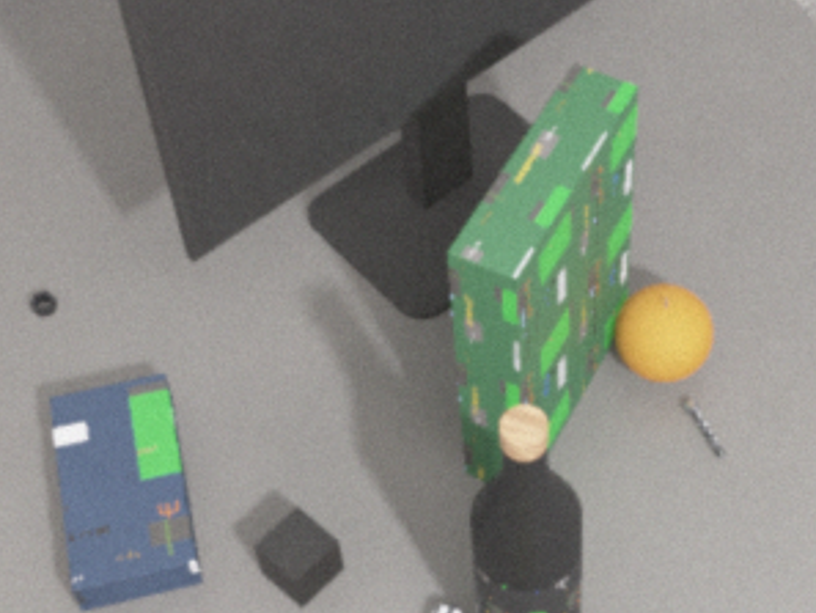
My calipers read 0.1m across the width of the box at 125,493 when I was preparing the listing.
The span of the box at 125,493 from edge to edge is 0.1m.
